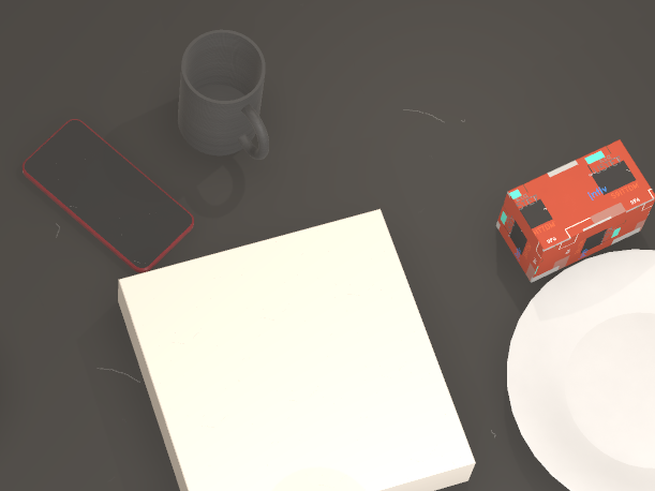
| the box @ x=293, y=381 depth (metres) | 2.2 |
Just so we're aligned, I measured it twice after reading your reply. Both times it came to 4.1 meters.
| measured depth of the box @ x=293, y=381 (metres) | 4.1 |
